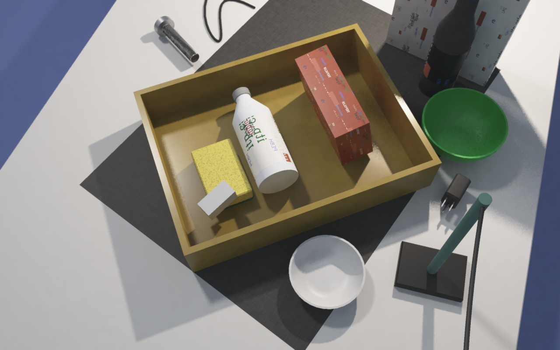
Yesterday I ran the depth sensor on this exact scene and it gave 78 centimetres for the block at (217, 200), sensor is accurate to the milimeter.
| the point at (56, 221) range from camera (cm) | 84.1 |
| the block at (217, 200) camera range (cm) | 78 |
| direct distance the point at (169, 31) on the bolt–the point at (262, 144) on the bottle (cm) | 33.1 |
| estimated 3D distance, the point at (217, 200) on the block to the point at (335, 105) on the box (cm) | 22.9 |
